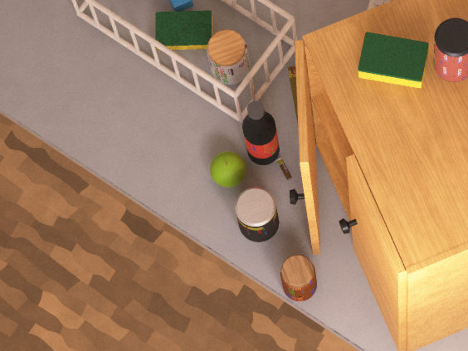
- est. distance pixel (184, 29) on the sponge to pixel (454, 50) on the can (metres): 0.9
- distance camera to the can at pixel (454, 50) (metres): 3.4
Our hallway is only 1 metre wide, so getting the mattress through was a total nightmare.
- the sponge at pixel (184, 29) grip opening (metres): 0.1
